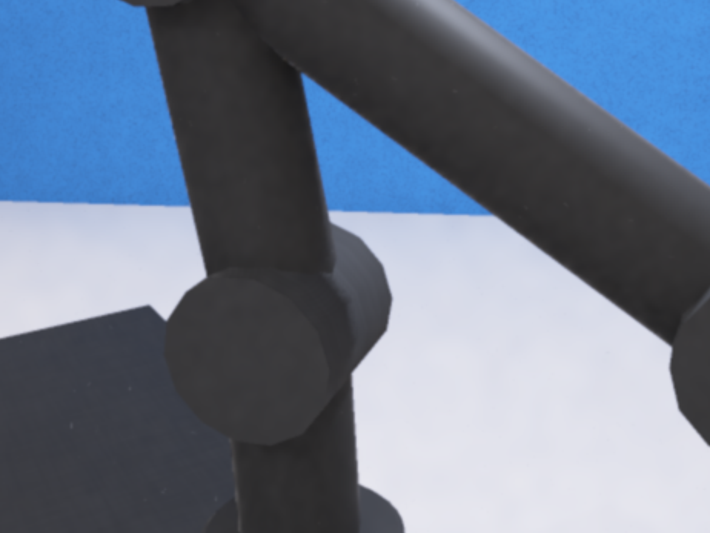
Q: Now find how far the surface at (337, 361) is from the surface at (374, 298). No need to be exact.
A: The surface at (374, 298) and the surface at (337, 361) are 2 inches apart.
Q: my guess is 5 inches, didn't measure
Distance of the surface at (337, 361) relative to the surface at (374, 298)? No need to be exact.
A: Measured in 3D, the distance from the surface at (374, 298) to the surface at (337, 361) is 2 inches.
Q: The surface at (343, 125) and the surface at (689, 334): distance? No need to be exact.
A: Straight-line distance, the surface at (343, 125) to the surface at (689, 334): 126 inches.
